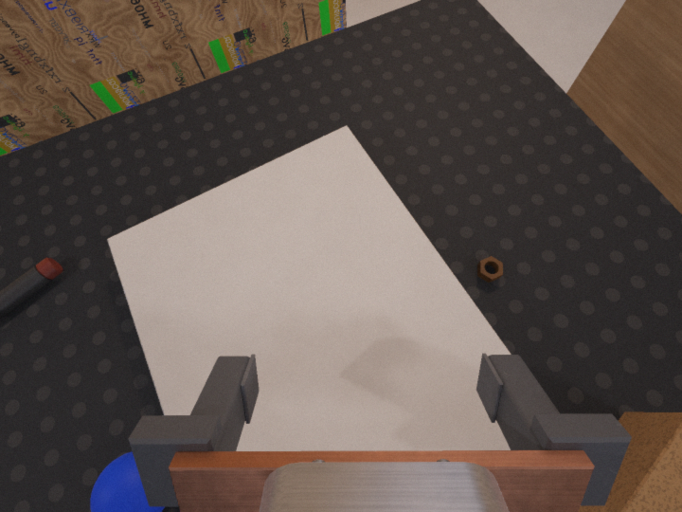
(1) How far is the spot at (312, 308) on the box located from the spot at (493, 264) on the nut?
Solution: 11.2 centimeters
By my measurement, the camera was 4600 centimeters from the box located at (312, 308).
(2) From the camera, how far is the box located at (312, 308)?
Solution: That 4600 centimeters doesn't fit this picture. I'd estimate 20.1 centimeters.
